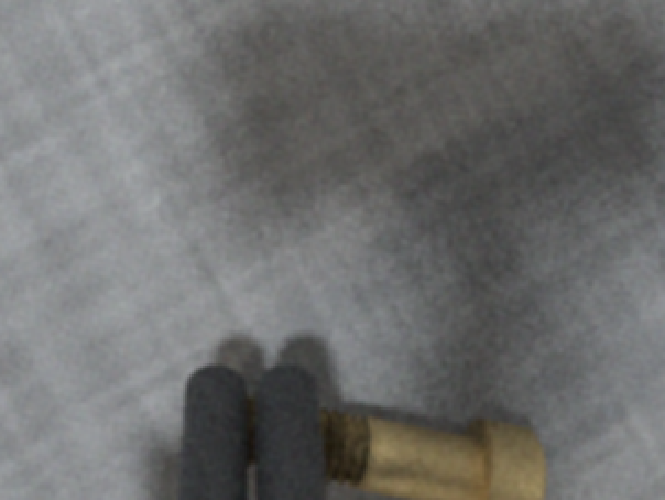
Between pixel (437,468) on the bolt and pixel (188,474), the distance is 0.034 metres.
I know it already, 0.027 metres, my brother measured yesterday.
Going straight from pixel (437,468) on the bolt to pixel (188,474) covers 0.027 metres.
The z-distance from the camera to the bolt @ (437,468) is 0.101 metres.
